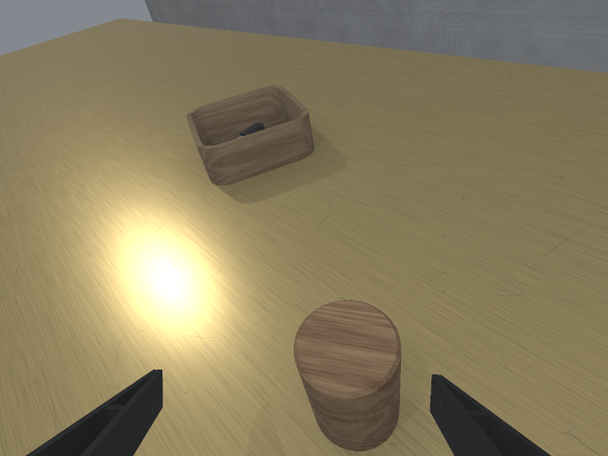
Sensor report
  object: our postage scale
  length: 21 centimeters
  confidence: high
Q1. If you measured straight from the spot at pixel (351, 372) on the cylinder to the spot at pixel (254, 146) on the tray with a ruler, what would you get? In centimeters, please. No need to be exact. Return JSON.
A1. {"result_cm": 22}

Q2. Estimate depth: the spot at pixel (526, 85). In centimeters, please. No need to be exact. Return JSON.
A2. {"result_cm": 36}

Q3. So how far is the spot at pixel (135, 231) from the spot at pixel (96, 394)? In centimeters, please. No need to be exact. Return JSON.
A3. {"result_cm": 13}

